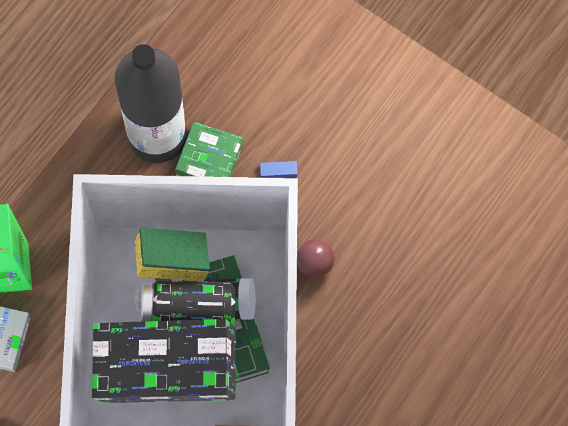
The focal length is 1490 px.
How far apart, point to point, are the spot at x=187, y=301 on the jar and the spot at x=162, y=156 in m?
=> about 0.31 m
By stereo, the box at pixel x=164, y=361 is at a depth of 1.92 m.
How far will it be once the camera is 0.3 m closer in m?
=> 1.62 m
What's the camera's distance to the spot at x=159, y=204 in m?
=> about 2.09 m
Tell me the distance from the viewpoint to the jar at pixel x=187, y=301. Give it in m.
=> about 1.99 m
